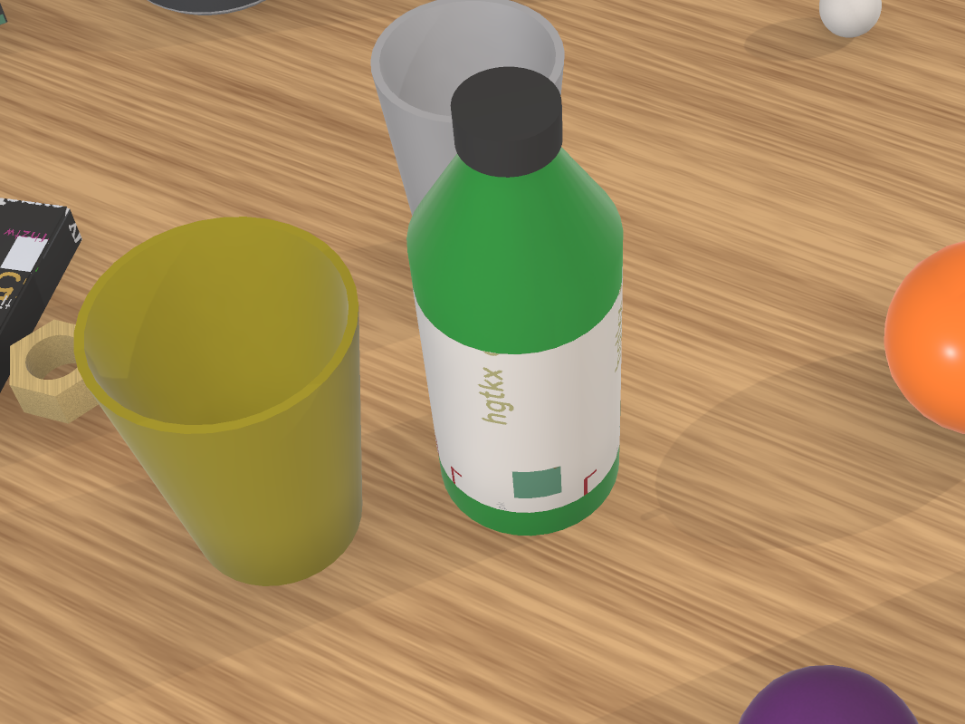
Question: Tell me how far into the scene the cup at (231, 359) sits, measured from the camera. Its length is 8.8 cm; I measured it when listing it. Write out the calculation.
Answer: True size = 8.8 cm (given)
Endpoints: (154, 236), (357, 528)
Size in the image = sqrt((357 - 154)^2 + (528 - 236)^2) = 356 px
Focal length: about 1470 px
Depth = focal length * true size / size in the image = 1470 * 8.8 / 356 = 36.3 cm
